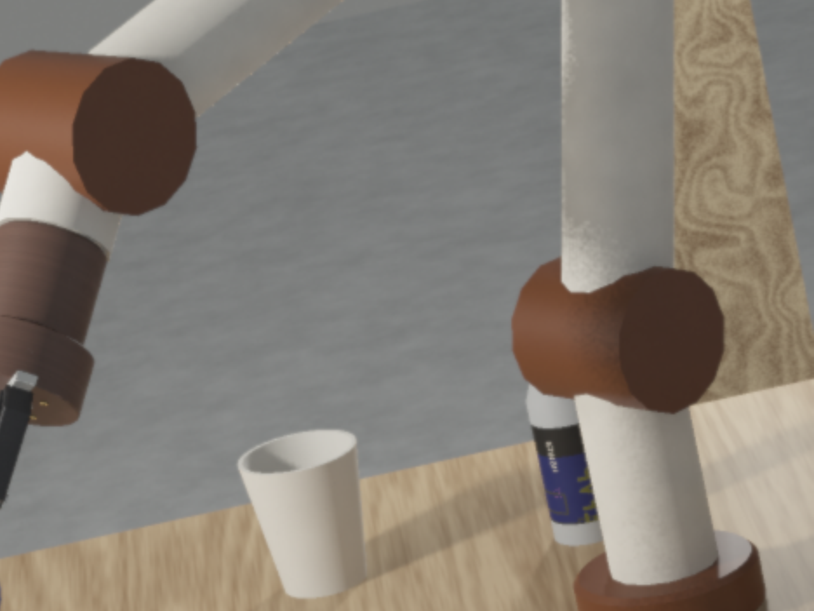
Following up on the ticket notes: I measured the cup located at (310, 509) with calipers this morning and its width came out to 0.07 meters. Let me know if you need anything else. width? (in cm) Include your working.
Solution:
Physical size ≈ 7.0 cm (your figure)
No estimate is needed, so the answer is 7.0 cm.
